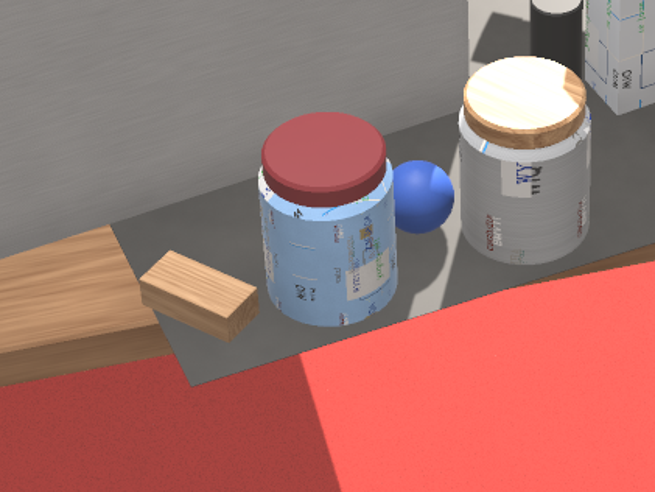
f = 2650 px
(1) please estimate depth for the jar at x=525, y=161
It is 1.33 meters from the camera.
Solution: 1.33 meters
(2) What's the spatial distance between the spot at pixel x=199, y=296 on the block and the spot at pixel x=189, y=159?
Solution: Approximately 0.1 meters
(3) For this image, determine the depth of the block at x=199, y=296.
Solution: Approximately 1.35 meters
